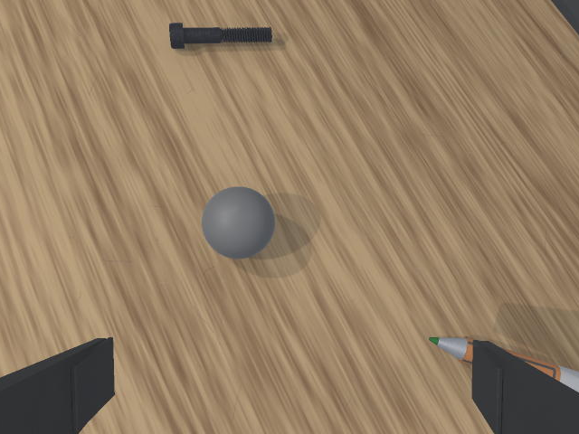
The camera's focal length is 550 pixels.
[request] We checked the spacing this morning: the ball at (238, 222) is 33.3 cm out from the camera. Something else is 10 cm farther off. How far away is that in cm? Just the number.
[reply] 43.3
